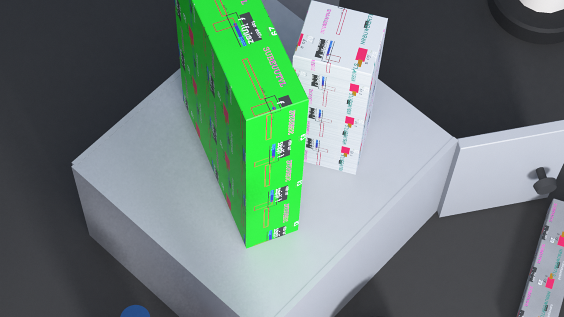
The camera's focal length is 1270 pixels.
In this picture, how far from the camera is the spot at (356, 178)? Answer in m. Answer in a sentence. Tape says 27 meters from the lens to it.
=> It looks closer to 1.391 meters, so I'd double-check that 27 meters.
